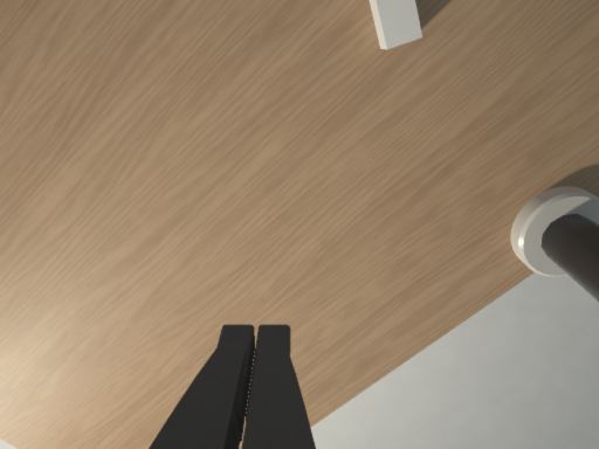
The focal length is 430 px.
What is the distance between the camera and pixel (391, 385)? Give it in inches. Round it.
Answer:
62
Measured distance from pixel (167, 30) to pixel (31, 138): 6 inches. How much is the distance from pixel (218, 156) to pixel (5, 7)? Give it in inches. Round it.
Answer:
8
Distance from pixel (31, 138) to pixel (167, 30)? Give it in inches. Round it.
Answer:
6
